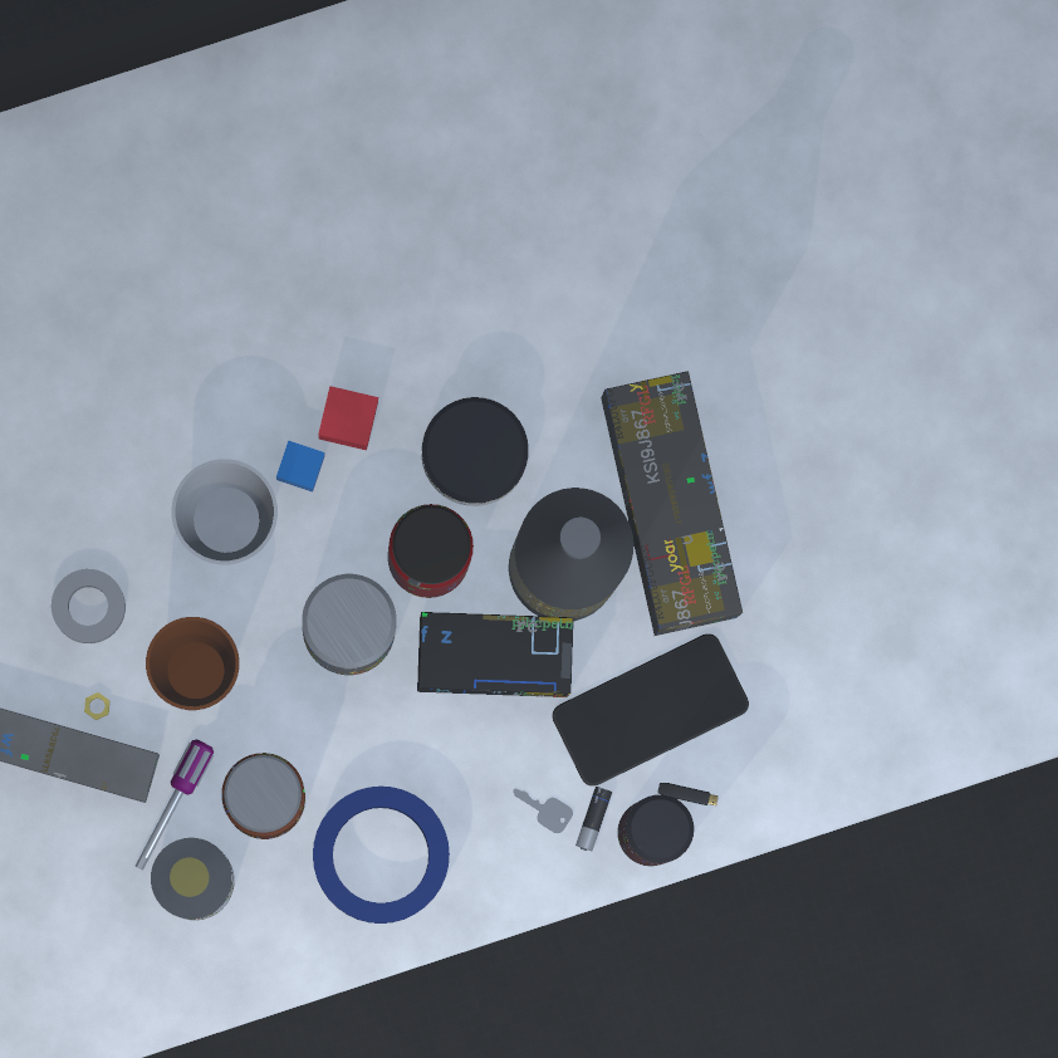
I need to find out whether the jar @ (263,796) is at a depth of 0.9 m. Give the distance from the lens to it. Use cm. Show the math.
Actual span ~ 6.4 cm
Edge pixels: (221, 796), (304, 796)
Apparent span = 304 - 221 = 83 px
Focal length ~ 5580 px
Distance from the camera = focal length * actual span / apparent span = 5580 * 6.4 / 83 = 430.3 cm
